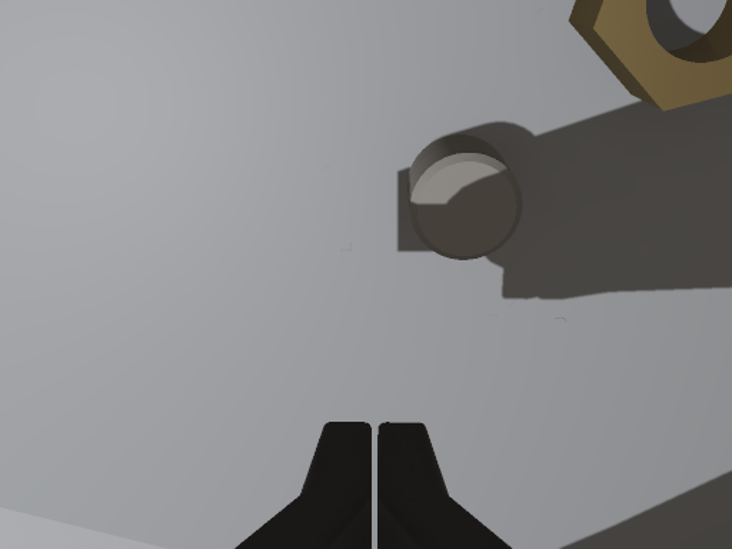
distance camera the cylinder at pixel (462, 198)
0.15 metres
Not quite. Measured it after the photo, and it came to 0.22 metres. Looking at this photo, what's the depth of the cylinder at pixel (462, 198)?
0.22 metres
